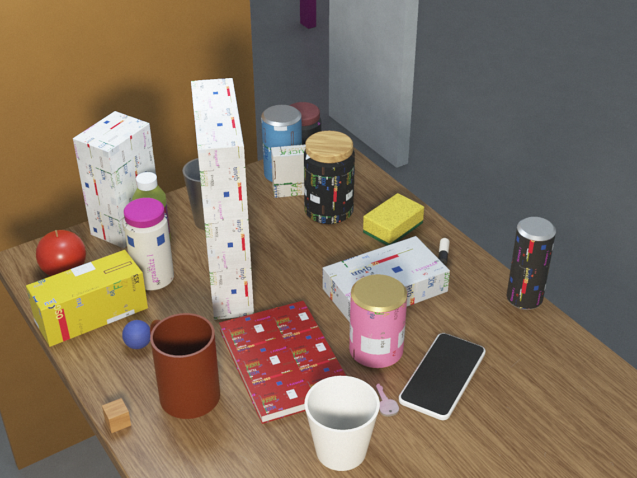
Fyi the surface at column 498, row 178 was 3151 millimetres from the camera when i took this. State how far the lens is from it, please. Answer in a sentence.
It's 3151 millimetres.
